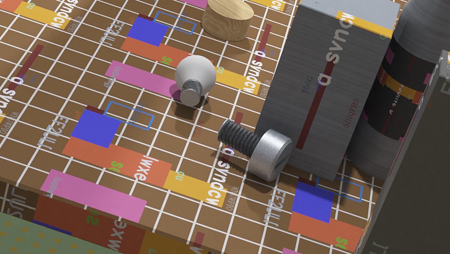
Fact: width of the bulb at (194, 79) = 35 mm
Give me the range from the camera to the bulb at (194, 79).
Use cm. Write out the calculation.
Actual size ≈ 3.5 cm (from the question)
Edges: (178, 64), (207, 92)
Size in the image = √((207 - 178)² + (92 - 64)²) = 40 px
Focal length ≈ 1170 px
Depth = focal length × actual size / size in the image = 1170 × 3.5 / 40 = 102.4 cm
